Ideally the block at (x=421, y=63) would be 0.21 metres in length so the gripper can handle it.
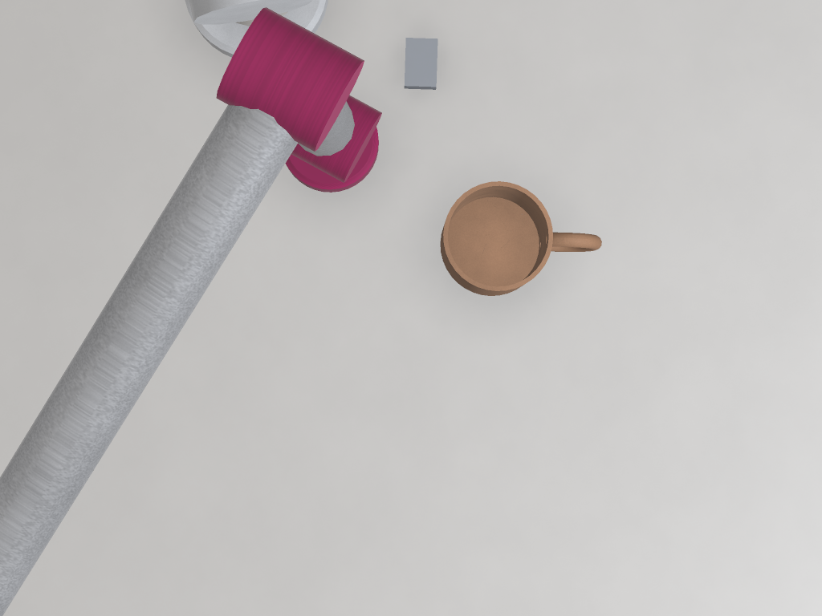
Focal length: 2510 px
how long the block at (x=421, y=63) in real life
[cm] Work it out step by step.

Depth: about 177.7 cm
Opposite edges: (420, 88), (421, 38)
Span in the image = sqrt((421 - 420)^2 + (88 - 38)^2) = 50 px
Actual span = depth * span in the image / focal length = 177.7 * 50 / 2510 = 3.5 cm
